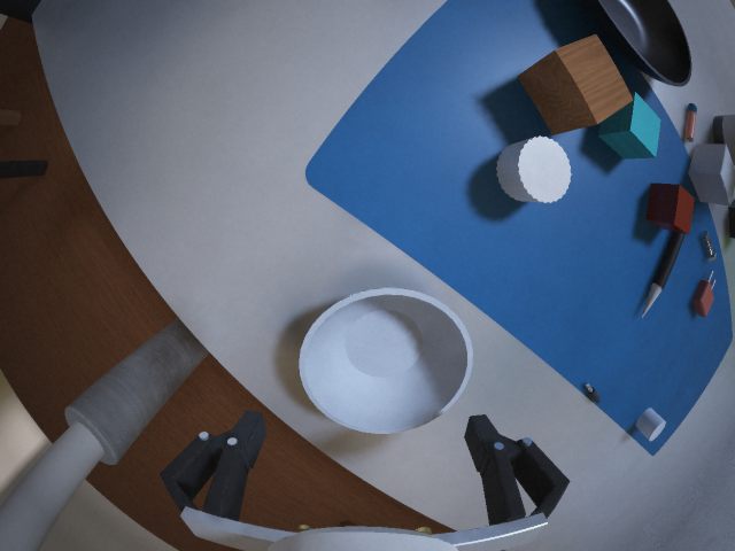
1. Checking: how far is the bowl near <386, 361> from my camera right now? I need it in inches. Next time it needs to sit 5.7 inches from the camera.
6.8
